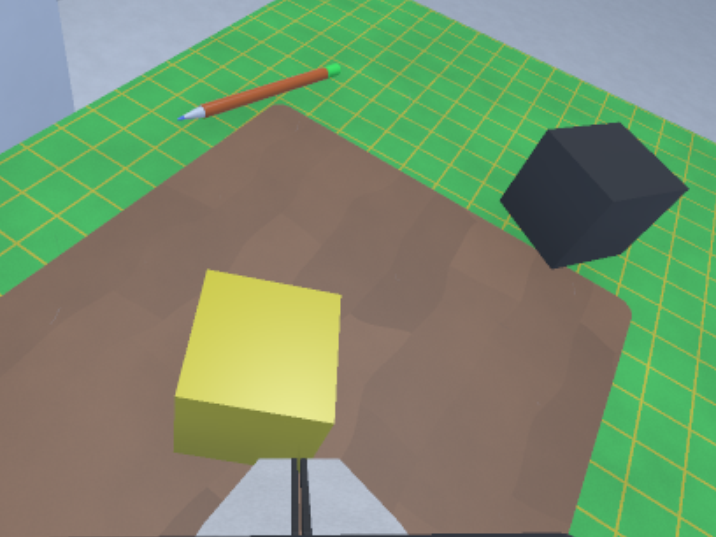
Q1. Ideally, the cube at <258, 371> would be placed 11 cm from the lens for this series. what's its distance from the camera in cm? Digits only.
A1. 14.8

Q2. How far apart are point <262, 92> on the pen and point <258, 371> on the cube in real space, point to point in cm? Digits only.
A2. 19

